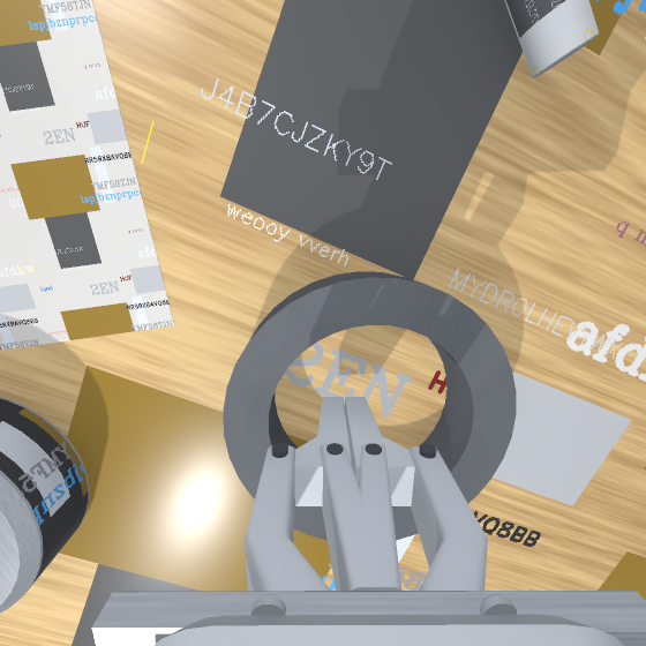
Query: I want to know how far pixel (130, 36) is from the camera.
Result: The camera is 108 mm from pixel (130, 36).
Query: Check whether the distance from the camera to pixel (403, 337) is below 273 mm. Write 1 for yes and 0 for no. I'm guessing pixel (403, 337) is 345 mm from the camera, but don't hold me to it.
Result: 1
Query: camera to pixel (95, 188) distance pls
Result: Approximately 118 mm.
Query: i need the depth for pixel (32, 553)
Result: Somewhere near 116 mm.
